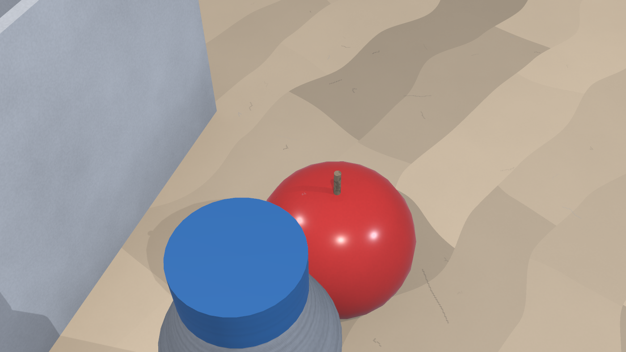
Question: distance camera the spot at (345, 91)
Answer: 34.4 cm.

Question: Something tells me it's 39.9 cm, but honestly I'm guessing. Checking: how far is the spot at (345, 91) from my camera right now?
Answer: 34.4 cm.

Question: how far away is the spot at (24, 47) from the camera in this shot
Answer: 19.1 cm.

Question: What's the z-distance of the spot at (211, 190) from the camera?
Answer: 29.9 cm.

